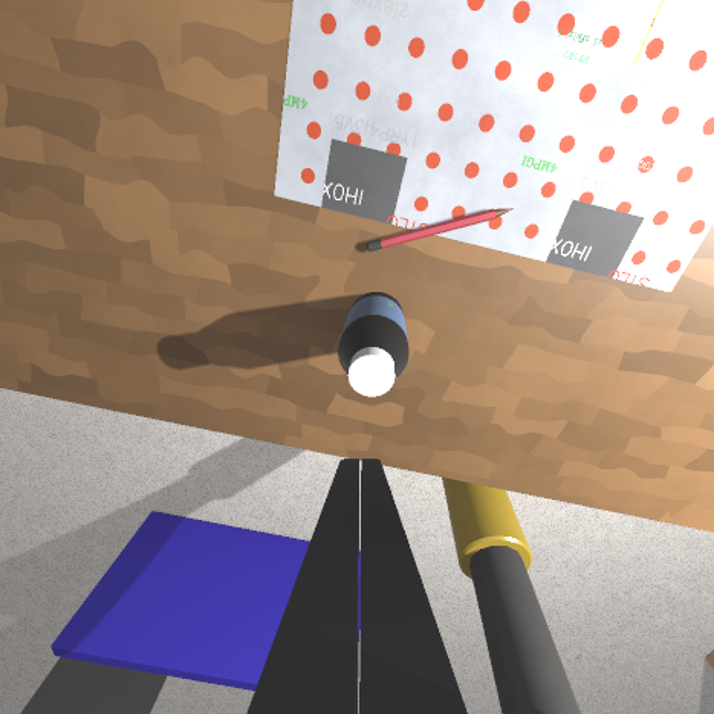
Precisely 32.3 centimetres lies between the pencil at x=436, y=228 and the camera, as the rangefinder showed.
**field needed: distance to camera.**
32.3 centimetres

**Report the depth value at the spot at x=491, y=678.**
approximately 191.5 centimetres

